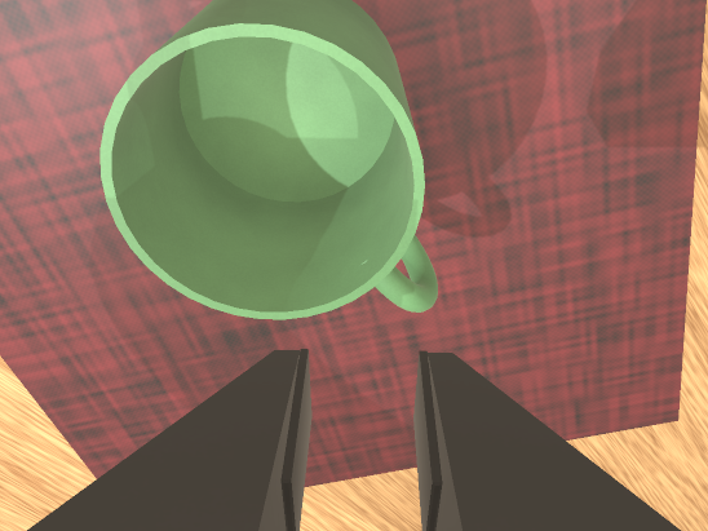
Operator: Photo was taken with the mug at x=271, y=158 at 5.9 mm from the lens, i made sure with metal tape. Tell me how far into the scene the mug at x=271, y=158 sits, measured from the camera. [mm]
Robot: 5.9 mm can't be right. It looks like about 245 mm.
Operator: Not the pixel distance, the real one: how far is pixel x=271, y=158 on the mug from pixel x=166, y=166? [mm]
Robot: ~49 mm
